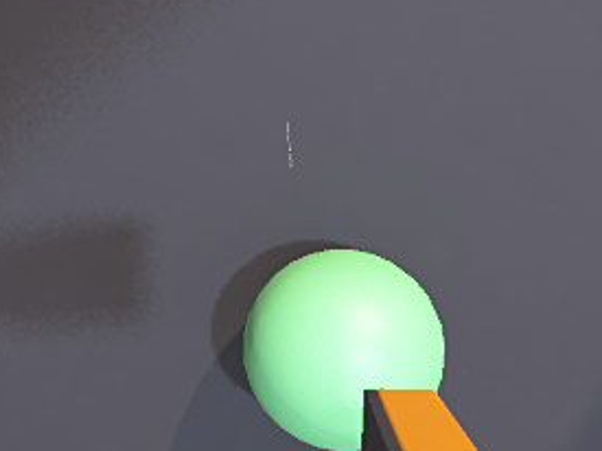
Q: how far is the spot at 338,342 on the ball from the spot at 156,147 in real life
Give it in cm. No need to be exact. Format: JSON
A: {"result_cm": 10}
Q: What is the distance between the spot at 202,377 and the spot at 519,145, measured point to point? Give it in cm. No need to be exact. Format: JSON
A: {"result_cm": 15}
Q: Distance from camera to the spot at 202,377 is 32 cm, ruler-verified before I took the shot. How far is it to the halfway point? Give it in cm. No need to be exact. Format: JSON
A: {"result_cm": 16}
